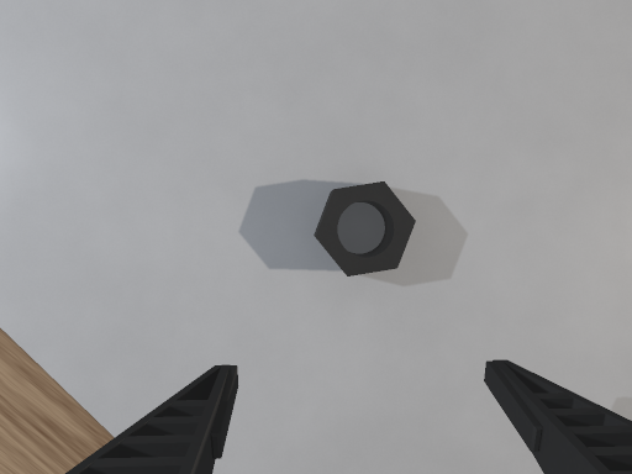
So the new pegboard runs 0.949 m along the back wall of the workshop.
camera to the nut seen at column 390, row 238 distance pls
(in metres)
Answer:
0.199
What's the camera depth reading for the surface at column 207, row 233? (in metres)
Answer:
0.213
